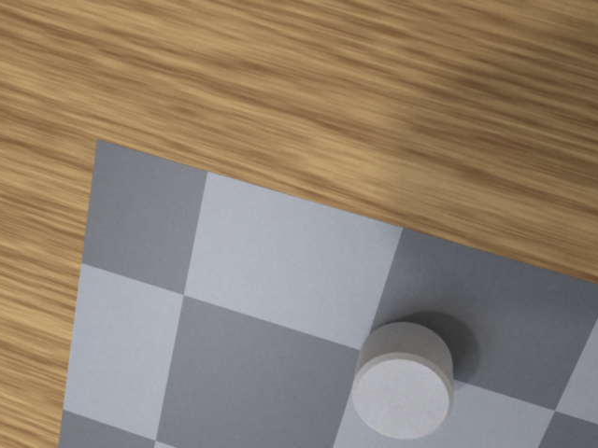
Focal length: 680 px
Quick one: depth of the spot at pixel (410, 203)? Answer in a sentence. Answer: Measured from the camera, the spot at pixel (410, 203) is 186 millimeters away.
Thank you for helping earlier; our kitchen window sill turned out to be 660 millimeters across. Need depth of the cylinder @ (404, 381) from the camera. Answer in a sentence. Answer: Seen from the camera, the cylinder @ (404, 381) lies at a depth of 182 millimeters.
